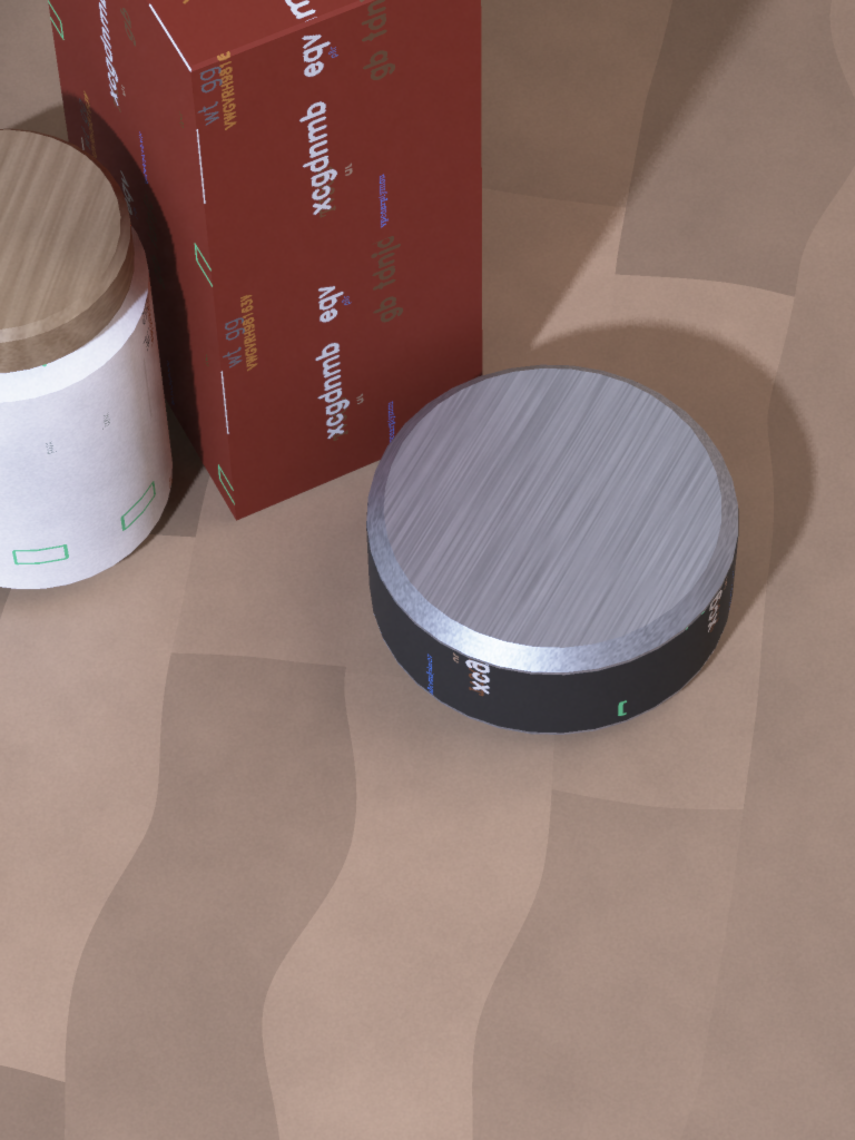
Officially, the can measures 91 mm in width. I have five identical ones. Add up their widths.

455 mm

